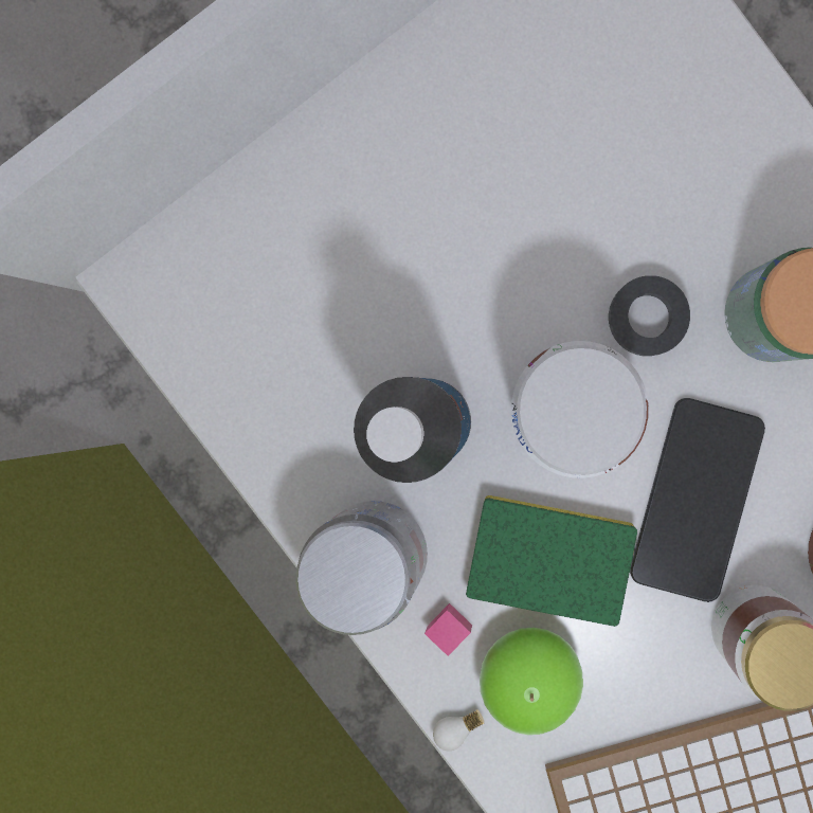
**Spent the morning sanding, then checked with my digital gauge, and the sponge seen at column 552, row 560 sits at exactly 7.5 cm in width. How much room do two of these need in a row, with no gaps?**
15 cm

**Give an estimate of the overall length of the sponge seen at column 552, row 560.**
Approximately 11 cm

